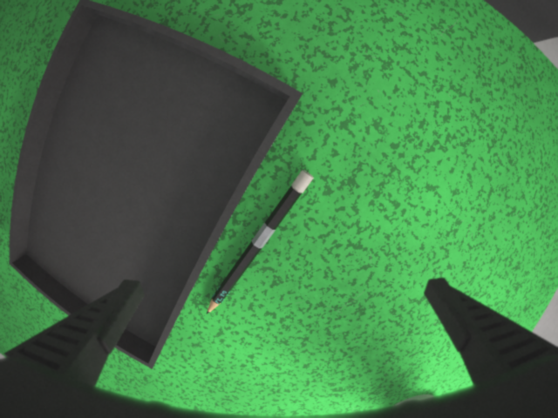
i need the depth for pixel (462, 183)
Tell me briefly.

0.197 meters.

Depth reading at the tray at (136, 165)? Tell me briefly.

Depth: 0.191 meters.

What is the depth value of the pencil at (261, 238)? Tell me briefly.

Approximately 0.2 meters.

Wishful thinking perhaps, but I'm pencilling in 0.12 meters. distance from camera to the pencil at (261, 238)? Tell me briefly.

0.2 meters or so.

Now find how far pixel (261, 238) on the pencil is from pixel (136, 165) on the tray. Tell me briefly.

Approximately 0.114 meters.

